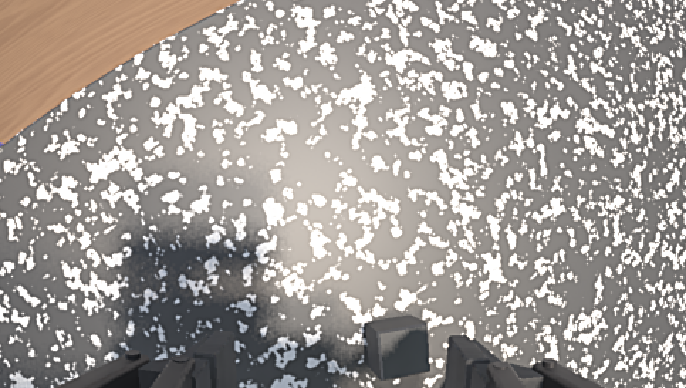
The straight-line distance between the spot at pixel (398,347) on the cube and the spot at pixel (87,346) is 13.7 cm.
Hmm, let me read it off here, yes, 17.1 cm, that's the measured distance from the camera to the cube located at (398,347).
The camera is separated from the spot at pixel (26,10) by 91.4 cm.
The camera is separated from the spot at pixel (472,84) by 21.2 cm.
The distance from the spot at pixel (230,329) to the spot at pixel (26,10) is 123 cm.
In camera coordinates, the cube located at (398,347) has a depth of 17.1 cm.
